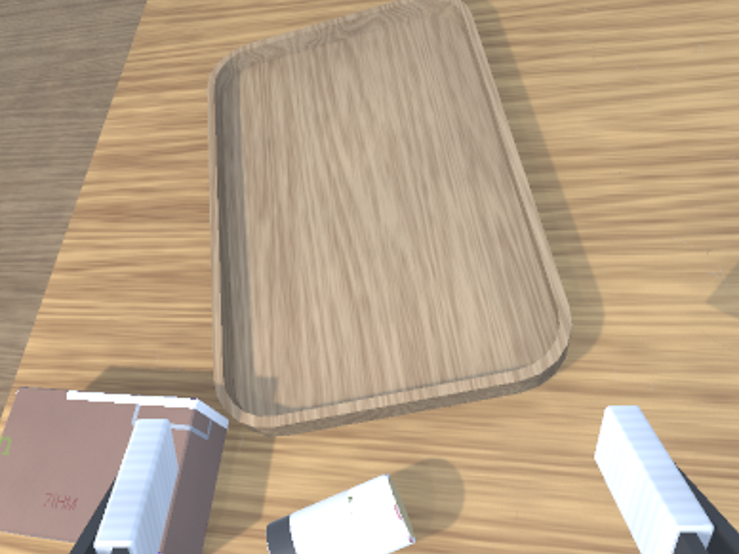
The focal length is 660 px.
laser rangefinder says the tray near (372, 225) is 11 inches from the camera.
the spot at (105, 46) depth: 56.9 inches
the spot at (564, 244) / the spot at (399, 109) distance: 3.9 inches
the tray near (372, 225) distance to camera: 11 inches
